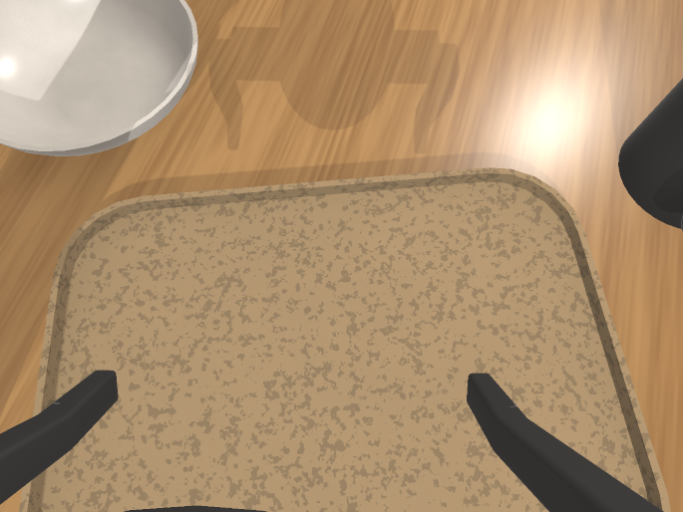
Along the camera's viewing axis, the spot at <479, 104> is 323 millimetres out.
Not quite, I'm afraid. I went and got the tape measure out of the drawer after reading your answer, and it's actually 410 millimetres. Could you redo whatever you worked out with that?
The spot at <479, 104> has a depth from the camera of 410 millimetres.
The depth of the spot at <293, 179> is 382 millimetres.
